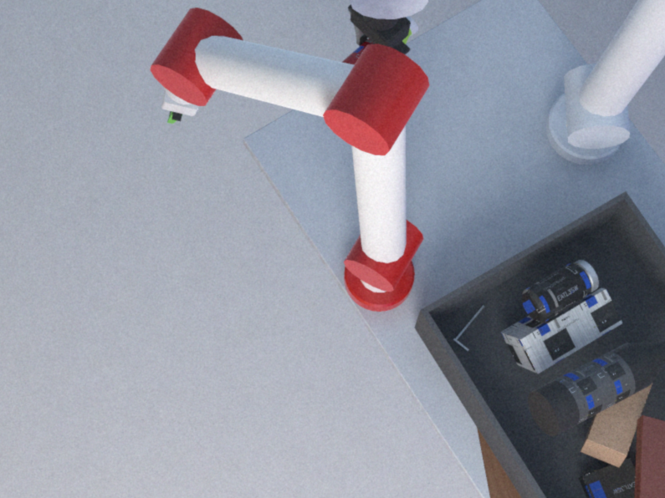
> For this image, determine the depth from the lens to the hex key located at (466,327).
about 7 feet
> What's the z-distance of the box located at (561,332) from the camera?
about 6.7 feet
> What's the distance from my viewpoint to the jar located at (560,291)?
about 6.6 feet
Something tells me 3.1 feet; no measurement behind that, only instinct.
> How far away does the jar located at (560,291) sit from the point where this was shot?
about 6.6 feet
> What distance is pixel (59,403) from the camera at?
about 9.6 feet
